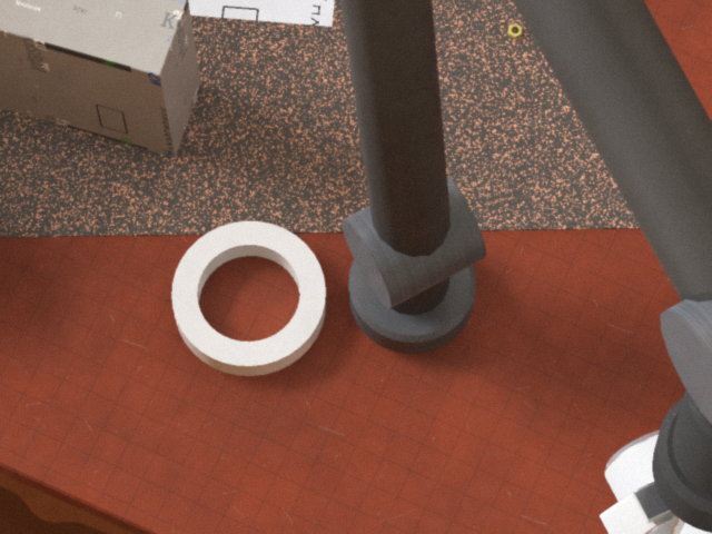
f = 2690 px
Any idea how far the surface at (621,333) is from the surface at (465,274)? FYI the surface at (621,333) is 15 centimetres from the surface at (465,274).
15 centimetres.
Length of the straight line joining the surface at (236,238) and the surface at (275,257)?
Approx. 4 centimetres.
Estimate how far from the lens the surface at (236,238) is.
Approx. 238 centimetres.
